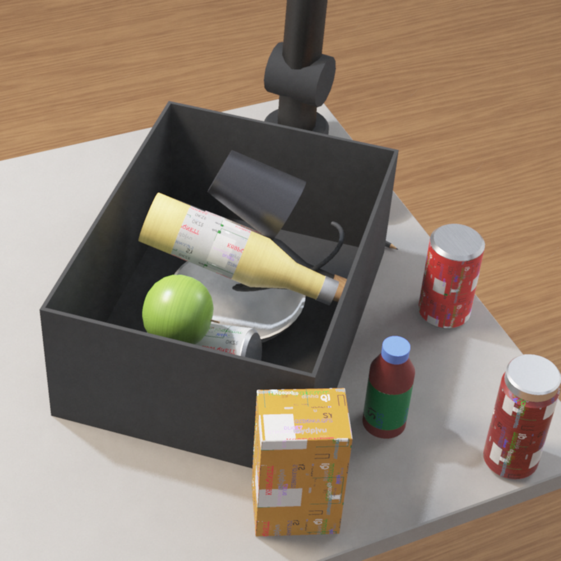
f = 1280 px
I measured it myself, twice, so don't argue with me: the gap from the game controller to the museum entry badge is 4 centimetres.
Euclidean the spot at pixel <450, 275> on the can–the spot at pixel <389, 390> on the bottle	20 centimetres
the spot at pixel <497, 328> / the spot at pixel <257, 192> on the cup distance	36 centimetres
